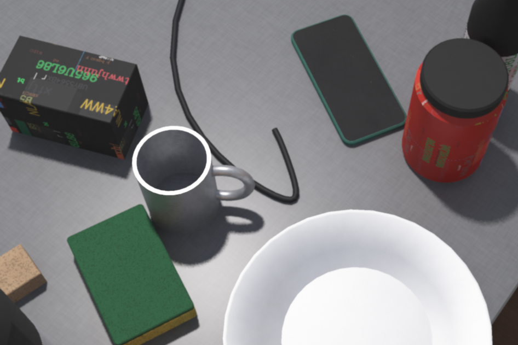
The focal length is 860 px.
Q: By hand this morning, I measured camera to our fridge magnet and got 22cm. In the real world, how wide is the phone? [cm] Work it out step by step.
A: Depth ≈ 89.7 cm
Edge pixels: (318, 94), (378, 64)
Apparent size = √((378 - 318)² + (94 - 64)²) = 67 px
Real size = depth · apparent size / focal length = 89.7 · 67 / 860 = 7.0 cm
